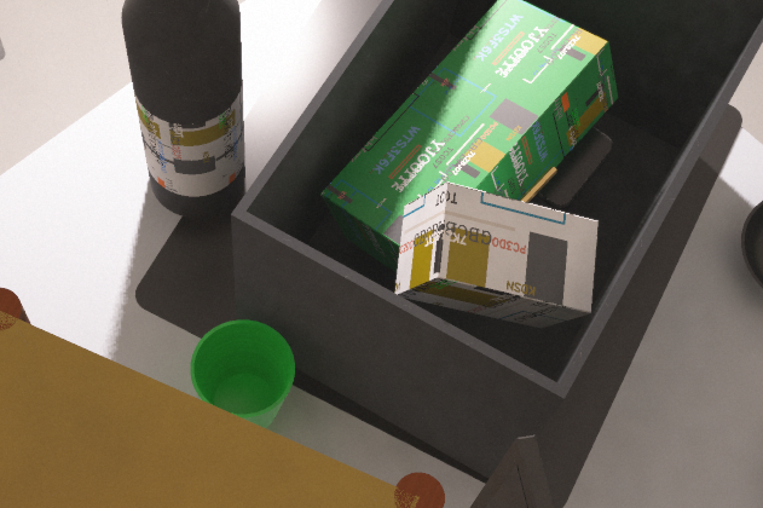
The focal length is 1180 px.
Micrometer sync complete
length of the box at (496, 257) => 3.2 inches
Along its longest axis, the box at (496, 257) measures 3.2 inches.
